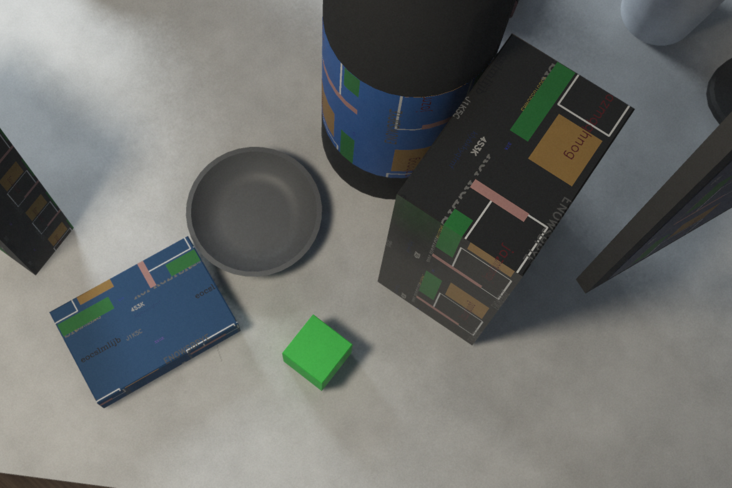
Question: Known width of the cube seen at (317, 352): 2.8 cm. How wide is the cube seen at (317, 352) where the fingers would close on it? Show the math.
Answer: Physical span = 2.8 cm (given)
Answer: 2.8 cm
